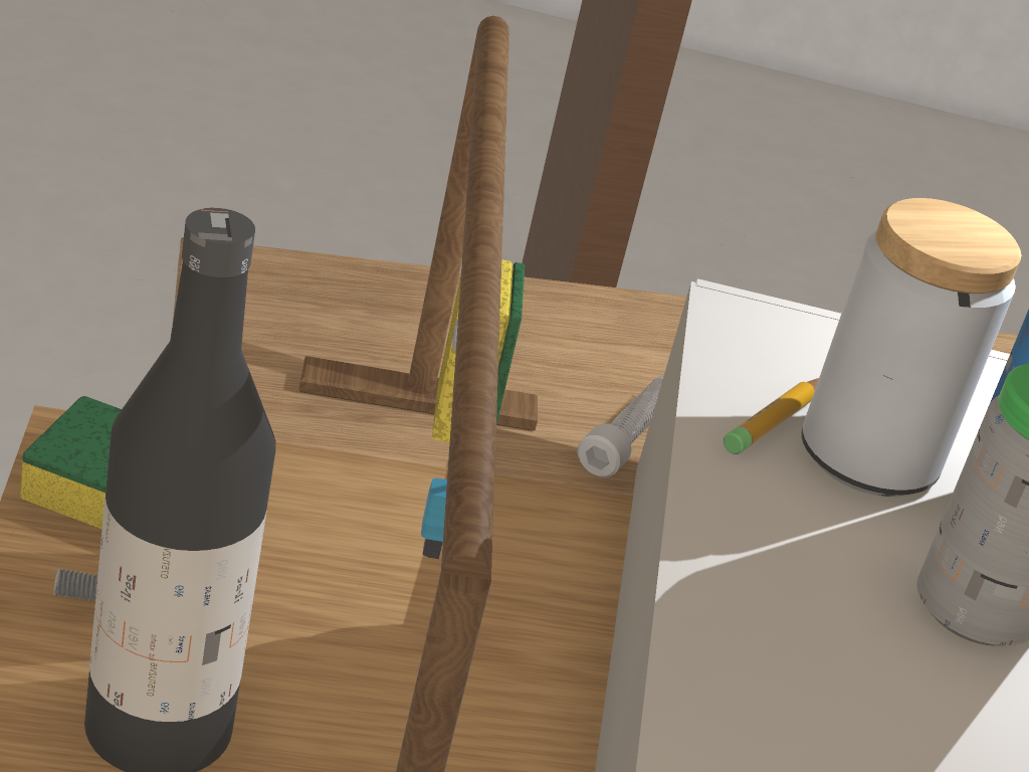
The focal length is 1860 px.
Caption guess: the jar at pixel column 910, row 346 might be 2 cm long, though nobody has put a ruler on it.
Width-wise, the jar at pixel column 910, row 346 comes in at 8 cm.
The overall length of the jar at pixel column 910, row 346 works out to 16 cm.
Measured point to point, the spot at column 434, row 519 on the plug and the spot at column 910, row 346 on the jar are 29 cm apart.
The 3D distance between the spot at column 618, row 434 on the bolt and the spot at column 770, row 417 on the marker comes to 20 cm.
